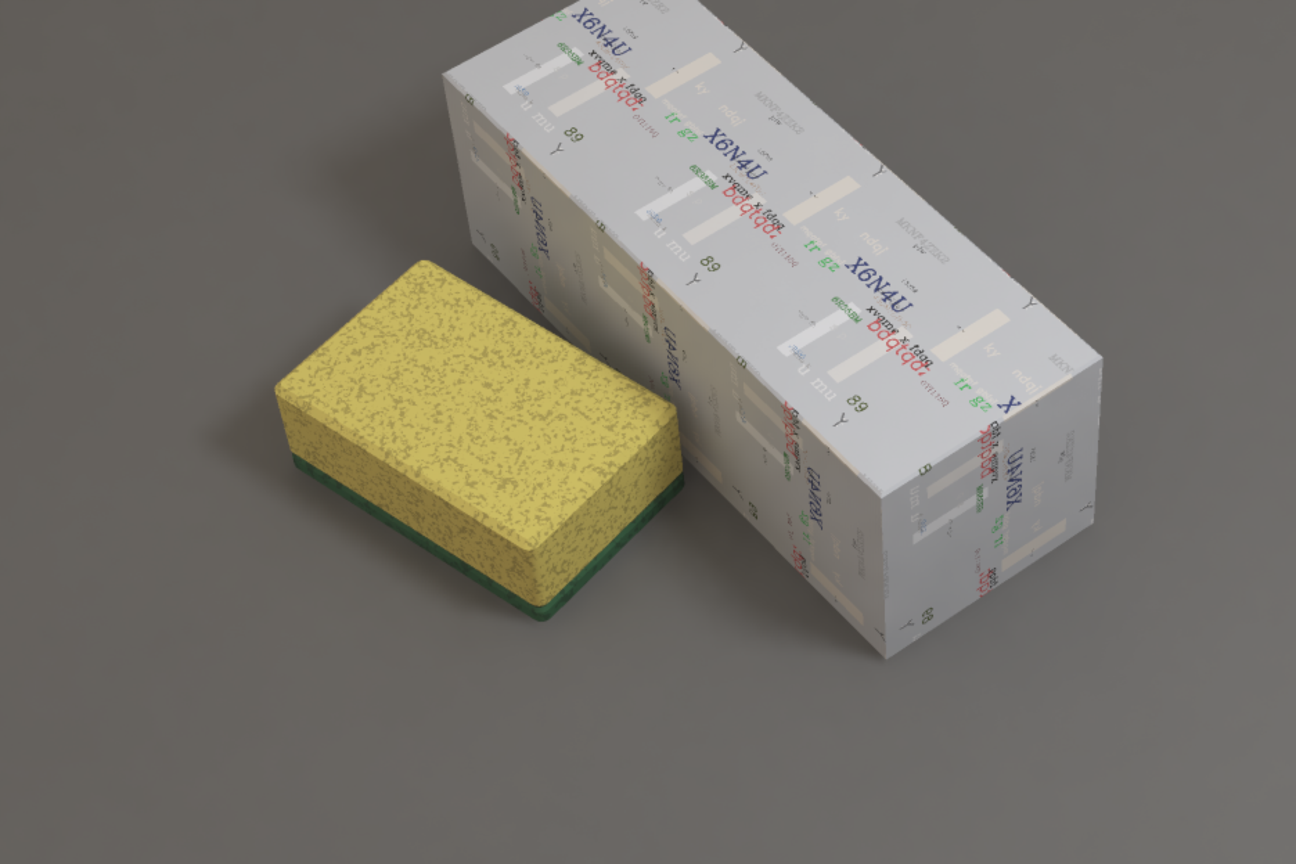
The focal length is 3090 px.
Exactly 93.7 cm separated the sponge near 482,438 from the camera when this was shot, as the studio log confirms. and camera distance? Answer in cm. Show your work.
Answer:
Distance from the camera = 93.7 cm (from the question)
There's nothing to calculate: the depth is 93.7 cm.
